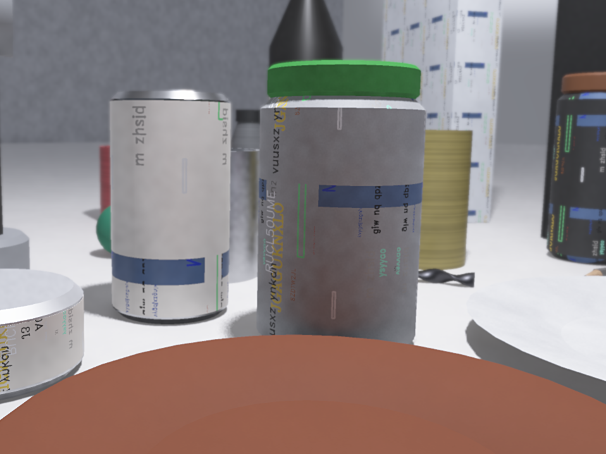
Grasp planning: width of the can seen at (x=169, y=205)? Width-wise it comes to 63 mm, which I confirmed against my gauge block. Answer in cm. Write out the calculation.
Physical size ≈ 6.3 cm (from the question)
There's nothing to calculate: the width is 6.3 cm.
